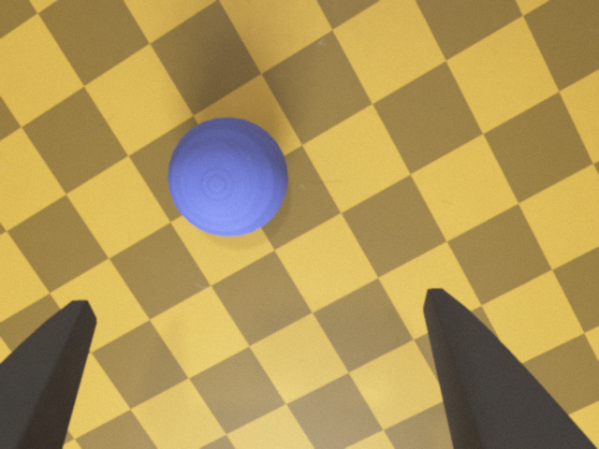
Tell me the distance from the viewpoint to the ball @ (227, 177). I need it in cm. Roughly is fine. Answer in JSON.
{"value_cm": 16}
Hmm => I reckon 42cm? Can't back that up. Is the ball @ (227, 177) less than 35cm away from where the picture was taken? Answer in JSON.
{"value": true}
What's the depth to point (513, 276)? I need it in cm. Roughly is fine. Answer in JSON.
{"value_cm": 20}
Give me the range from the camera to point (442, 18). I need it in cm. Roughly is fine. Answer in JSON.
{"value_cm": 19}
